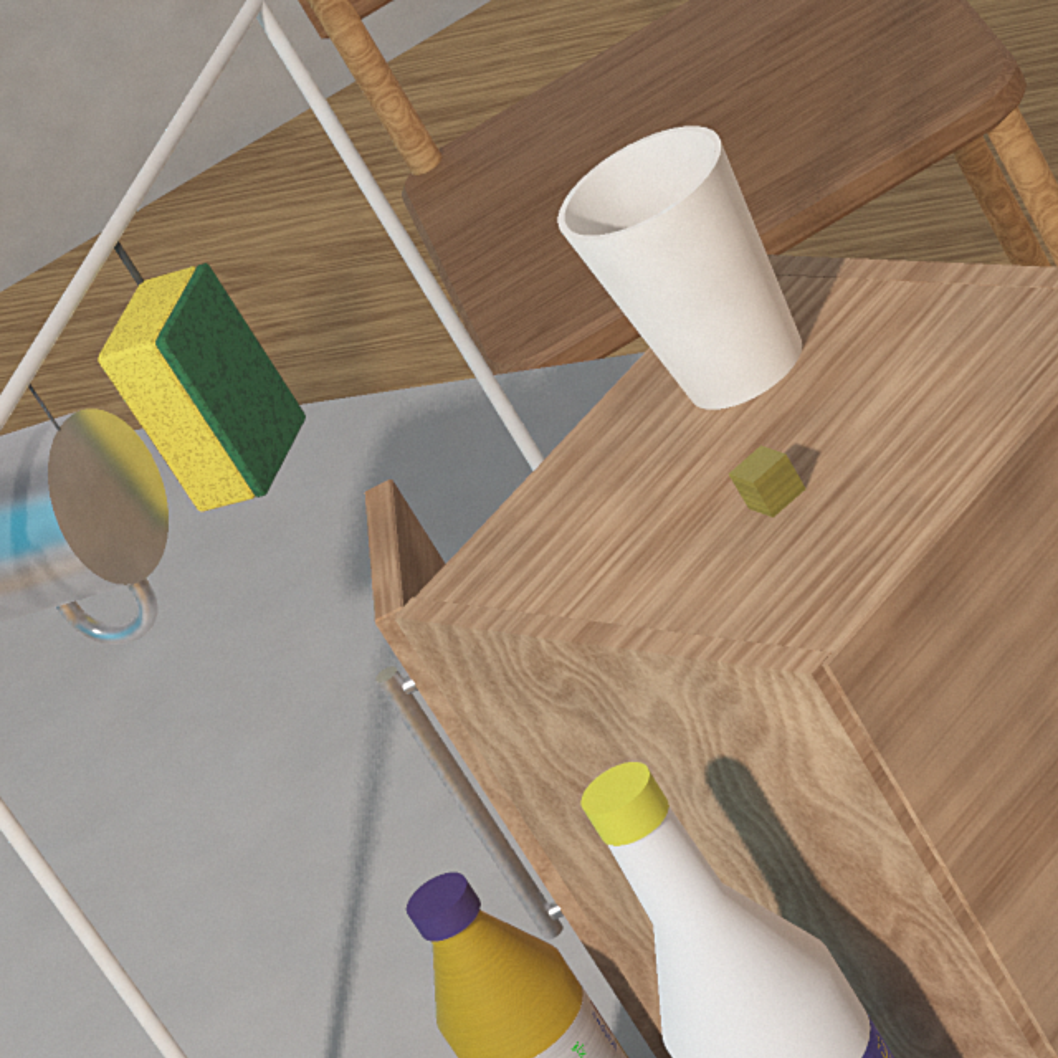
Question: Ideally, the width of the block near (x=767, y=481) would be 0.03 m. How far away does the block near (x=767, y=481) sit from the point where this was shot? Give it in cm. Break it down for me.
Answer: Physical size ≈ 2.4 cm
Edges: (745, 501), (789, 461)
Size in pixels = √((789 − 745)² + (501 − 461)²) = 59 px
Focal length ≈ 4920 px
Depth = focal length × physical size / size in pixels = 4920 × 2.4 / 59 = 200.1 cm
